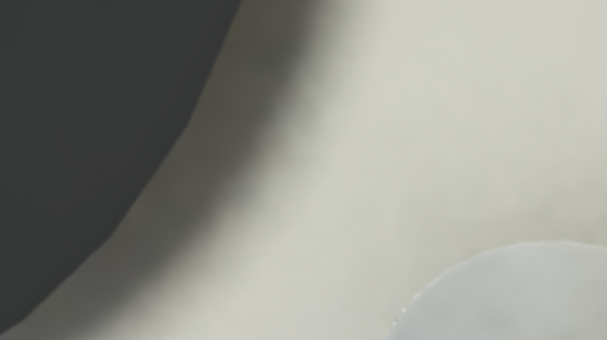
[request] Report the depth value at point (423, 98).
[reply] 5.2in
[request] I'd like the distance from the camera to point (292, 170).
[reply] 5.4in
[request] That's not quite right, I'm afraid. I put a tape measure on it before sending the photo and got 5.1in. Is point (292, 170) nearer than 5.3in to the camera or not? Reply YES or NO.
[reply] YES
